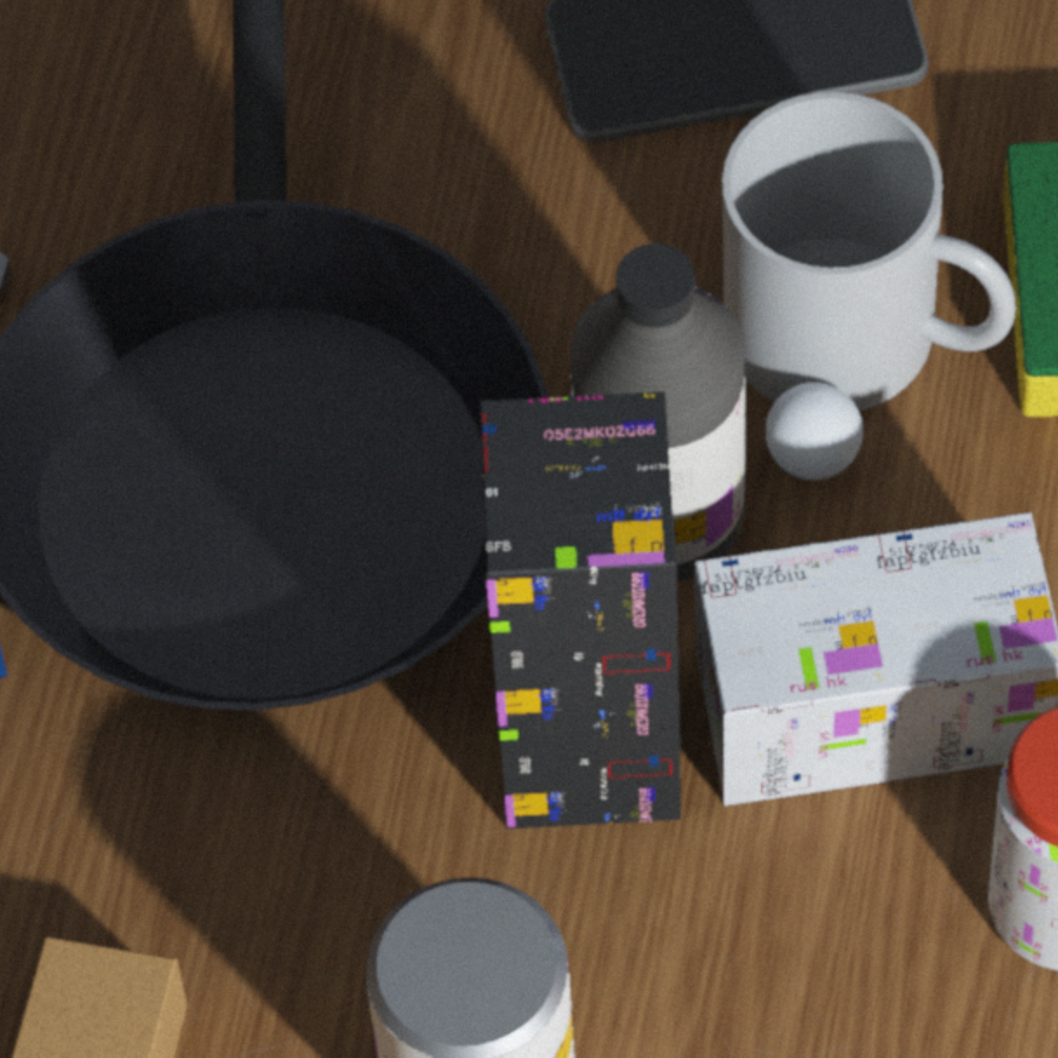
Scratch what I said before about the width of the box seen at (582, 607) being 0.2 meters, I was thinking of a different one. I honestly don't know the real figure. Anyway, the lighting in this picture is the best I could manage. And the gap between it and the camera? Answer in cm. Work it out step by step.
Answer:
Actual size ~ 6.8 cm
Opposite edges: (490, 615), (676, 605)
Size in the image = sqrt((676 - 490)**2 + (615 - 605)**2) = 186 px
Focal length ~ 5080 px
Distance = focal length * actual size / size in the image = 5080 * 6.8 / 186 = 185.7 cm
